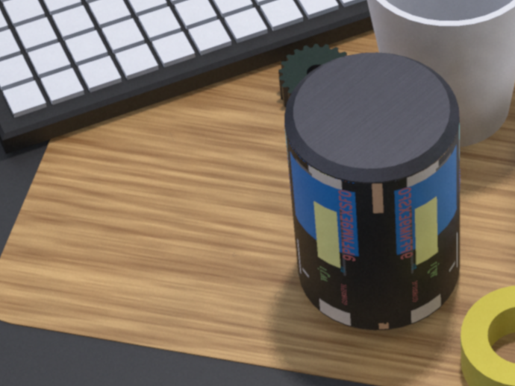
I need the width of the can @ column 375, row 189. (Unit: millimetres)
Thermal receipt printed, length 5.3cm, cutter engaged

72 millimetres

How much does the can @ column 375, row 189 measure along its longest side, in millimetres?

126 millimetres

